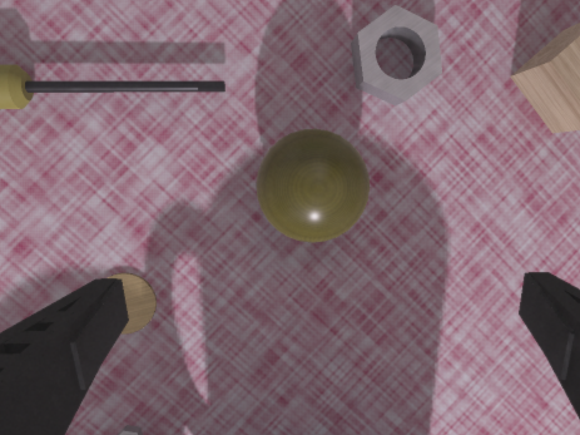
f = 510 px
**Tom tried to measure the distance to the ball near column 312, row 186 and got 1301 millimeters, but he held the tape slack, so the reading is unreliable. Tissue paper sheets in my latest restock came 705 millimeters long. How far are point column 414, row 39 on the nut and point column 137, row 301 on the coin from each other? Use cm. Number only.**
15.4

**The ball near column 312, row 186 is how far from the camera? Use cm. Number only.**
17

